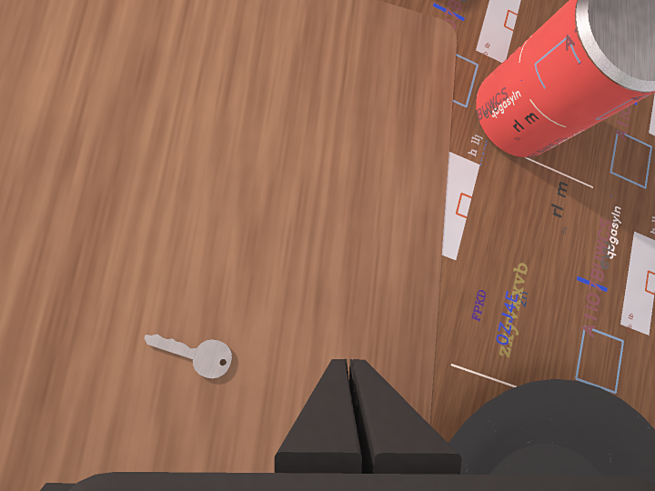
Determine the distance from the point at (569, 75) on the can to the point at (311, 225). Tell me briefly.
Around 18 cm.
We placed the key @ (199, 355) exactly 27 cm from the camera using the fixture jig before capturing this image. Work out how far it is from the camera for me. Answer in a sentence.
The depth is 27 cm.
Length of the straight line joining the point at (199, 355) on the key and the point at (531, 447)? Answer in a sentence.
It comes to 23 cm.
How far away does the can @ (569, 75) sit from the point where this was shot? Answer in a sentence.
The camera is 26 cm from the can @ (569, 75).
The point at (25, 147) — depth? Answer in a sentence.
That's 27 cm.
